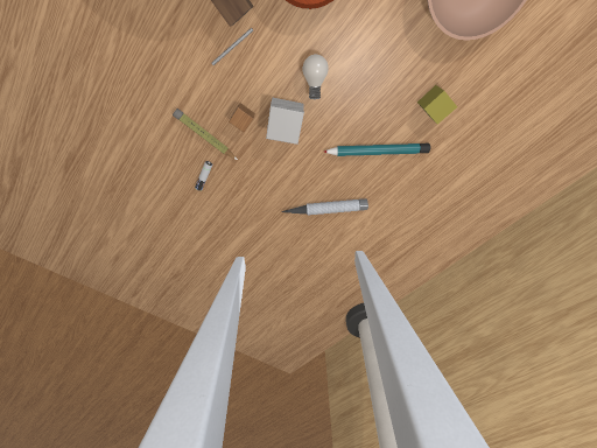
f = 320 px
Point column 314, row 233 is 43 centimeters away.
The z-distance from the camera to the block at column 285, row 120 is 30.9 centimeters.
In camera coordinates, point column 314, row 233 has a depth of 43 centimeters.
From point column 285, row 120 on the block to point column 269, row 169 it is 7.7 centimeters.
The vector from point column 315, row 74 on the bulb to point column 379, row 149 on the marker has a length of 10.8 centimeters.
